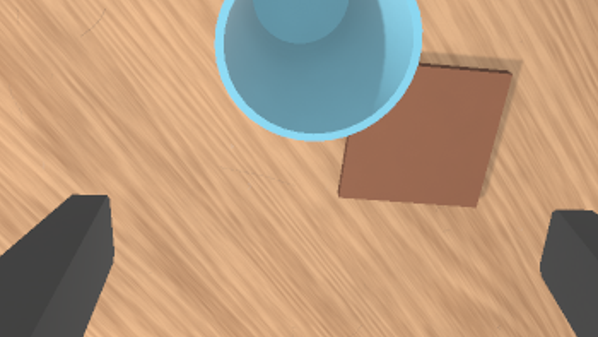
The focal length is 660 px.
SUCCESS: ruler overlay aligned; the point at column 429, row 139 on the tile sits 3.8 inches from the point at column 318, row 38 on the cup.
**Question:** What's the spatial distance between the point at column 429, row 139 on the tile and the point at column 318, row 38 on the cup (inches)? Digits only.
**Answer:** 3.8

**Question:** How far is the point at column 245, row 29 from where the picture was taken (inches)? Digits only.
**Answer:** 13.3

